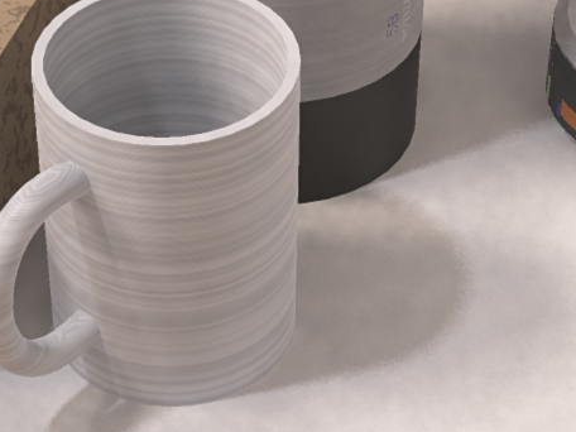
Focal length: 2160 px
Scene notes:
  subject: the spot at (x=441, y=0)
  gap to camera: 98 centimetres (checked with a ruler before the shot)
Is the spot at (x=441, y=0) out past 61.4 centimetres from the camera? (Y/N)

Y

